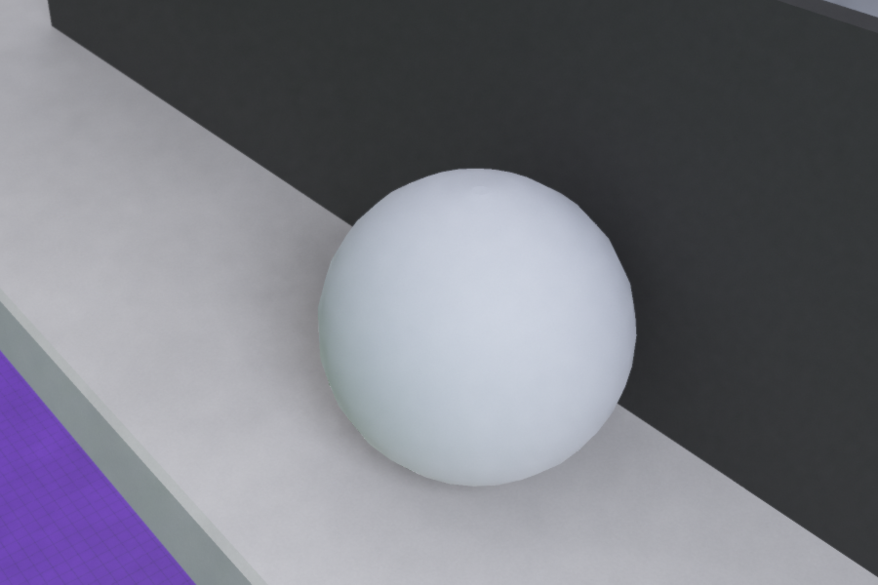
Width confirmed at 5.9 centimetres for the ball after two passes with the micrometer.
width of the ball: 5.9 centimetres
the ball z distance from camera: 20.8 centimetres
